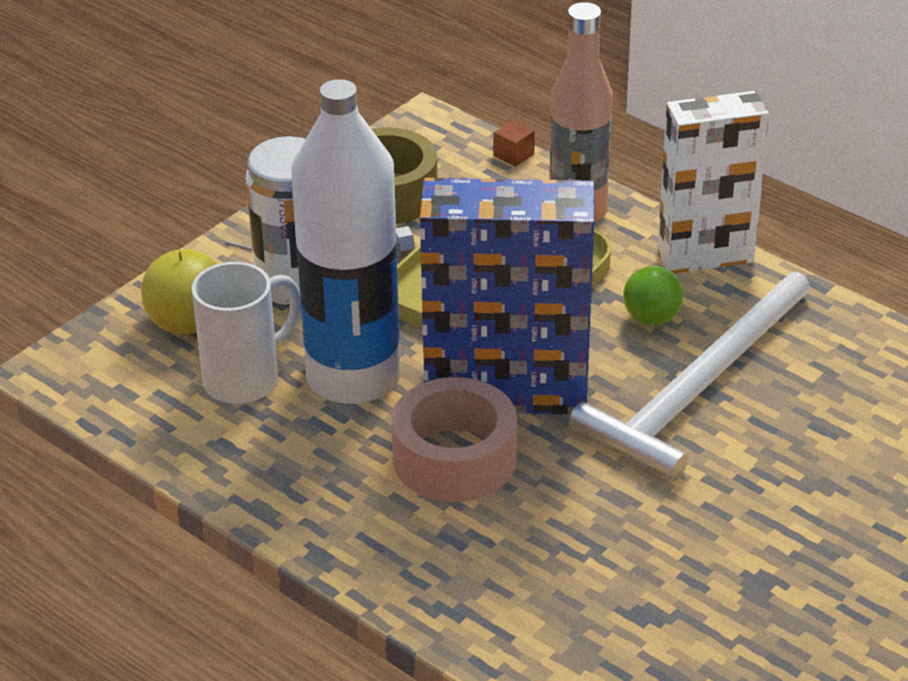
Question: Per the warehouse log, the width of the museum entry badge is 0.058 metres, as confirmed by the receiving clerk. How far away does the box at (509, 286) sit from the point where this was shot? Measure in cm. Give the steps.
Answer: Physical span: about 14.6 cm
Edges: (422, 294), (591, 298)
Apparent span = sqrt((591 - 422)^2 + (298 - 294)^2) = 169 px
Focal length: about 2120 px
Distance from the camera = focal length * physical span / apparent span = 2120 * 14.6 / 169 = 183.1 cm
